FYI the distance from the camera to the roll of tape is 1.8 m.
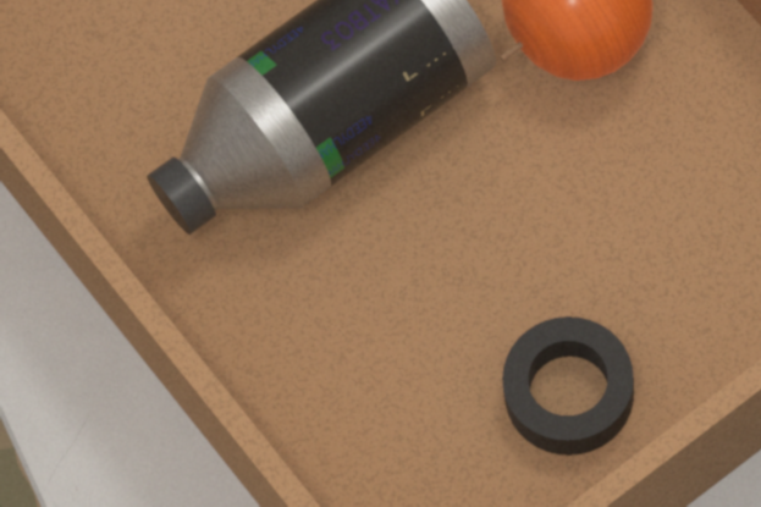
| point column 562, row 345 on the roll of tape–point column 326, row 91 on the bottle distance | 0.16 m. |
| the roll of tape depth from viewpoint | 1.8 m. |
